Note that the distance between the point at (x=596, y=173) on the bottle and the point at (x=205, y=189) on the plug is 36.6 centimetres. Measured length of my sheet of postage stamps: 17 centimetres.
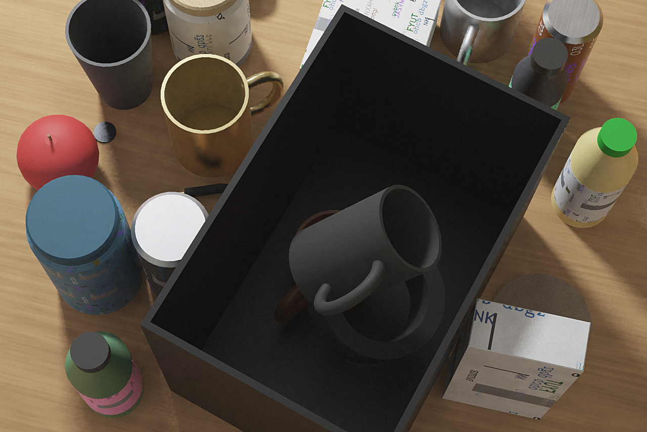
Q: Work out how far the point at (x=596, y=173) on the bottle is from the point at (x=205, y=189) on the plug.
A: It comes to 36.6 centimetres.
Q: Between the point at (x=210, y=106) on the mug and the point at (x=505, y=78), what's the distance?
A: 29.5 centimetres
